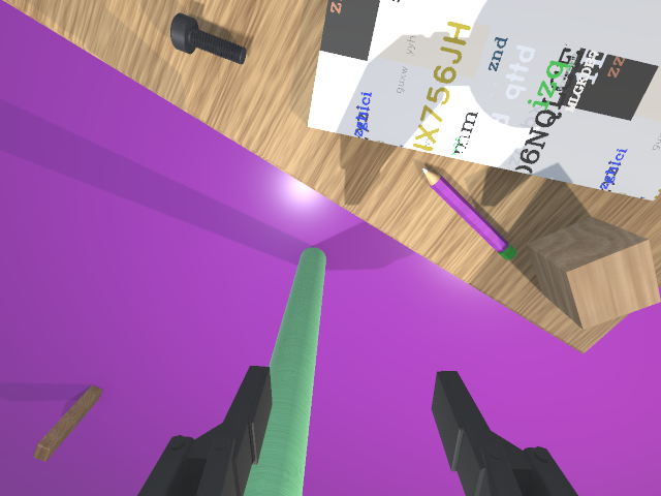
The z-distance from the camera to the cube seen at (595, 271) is 20 cm.
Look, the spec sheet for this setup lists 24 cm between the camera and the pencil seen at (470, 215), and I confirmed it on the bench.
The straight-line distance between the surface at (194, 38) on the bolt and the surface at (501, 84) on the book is 19 cm.
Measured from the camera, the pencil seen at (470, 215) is 24 cm away.
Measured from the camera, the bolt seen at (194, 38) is 20 cm away.
